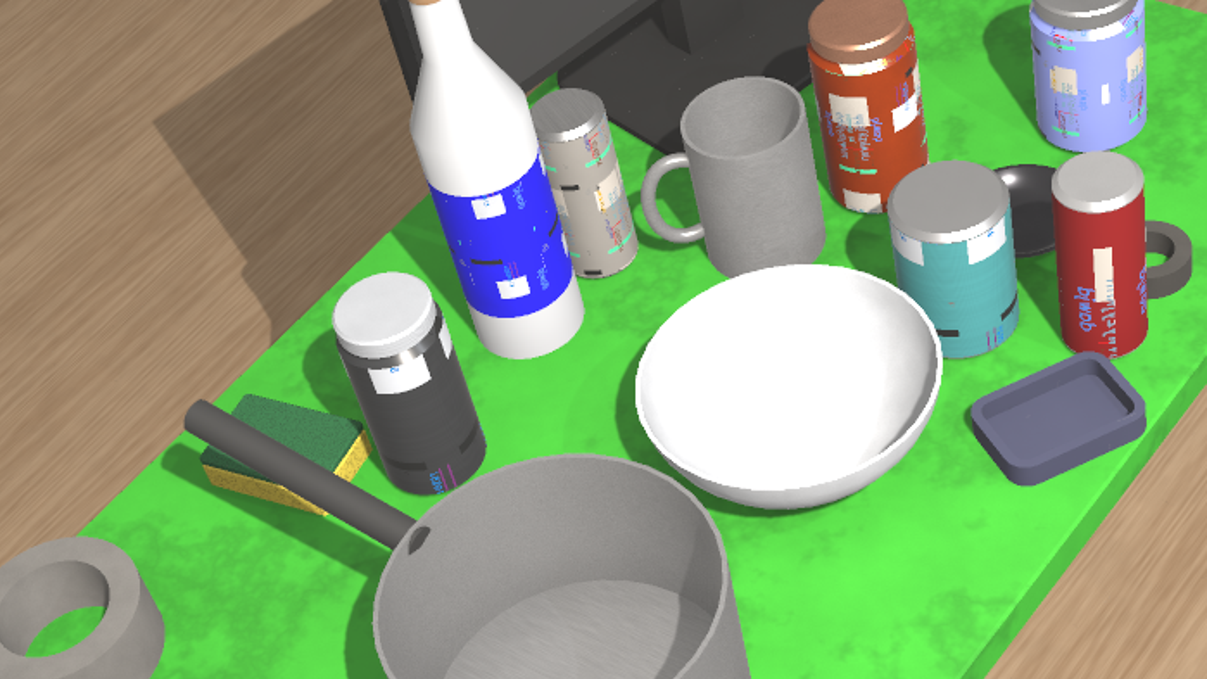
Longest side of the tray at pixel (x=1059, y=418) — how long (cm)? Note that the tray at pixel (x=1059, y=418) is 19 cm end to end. 19
